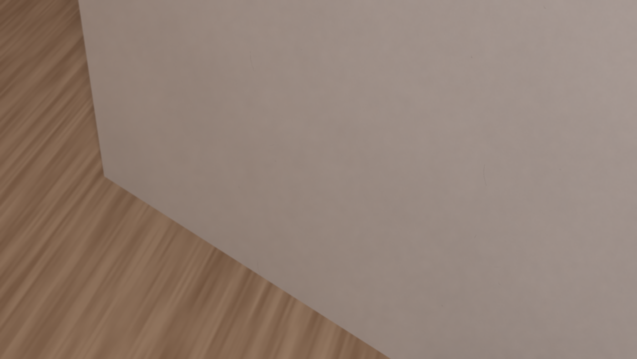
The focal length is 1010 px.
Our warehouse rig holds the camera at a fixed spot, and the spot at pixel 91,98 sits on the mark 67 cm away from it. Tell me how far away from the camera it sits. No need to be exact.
67 cm.
